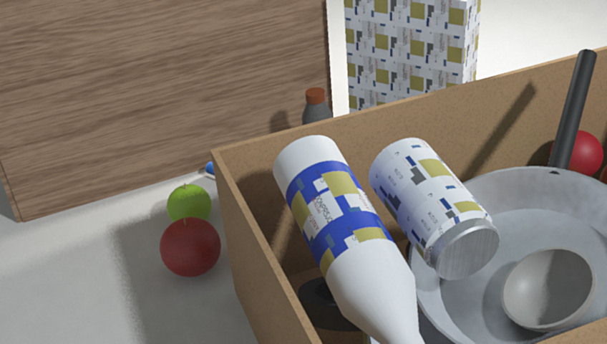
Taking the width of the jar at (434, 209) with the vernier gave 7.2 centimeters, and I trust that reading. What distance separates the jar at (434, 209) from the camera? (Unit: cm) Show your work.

True span ~ 7.2 cm (from the question)
Edges: (404, 232), (461, 184)
Span in the image = sqrt((461 - 404)**2 + (232 - 184)**2) = 75 px
Focal length ~ 740 px
Distance from the camera = focal length * true span / span in the image = 740 * 7.2 / 75 = 71.0 cm
